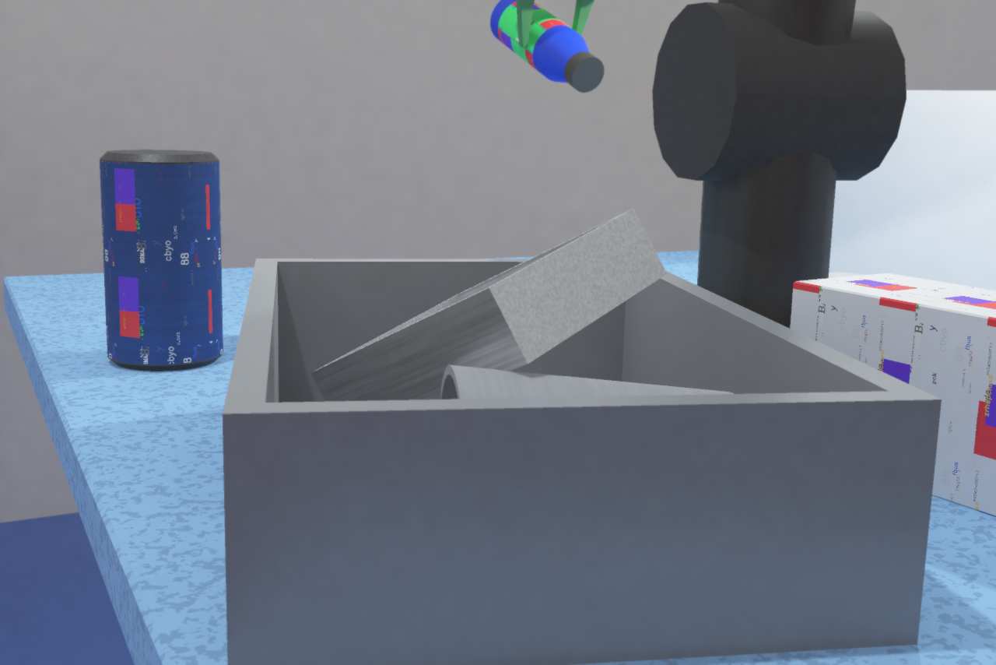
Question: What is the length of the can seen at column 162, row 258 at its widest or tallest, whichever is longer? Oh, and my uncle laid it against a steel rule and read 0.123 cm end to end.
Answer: About 0.123 m, going by the photo. Is 0.123 cm a typo?

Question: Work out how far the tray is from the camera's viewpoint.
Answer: Roughly 0.376 m

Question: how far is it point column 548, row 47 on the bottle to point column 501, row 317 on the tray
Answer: Roughly 0.629 m

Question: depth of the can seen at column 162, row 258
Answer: Roughly 0.658 m

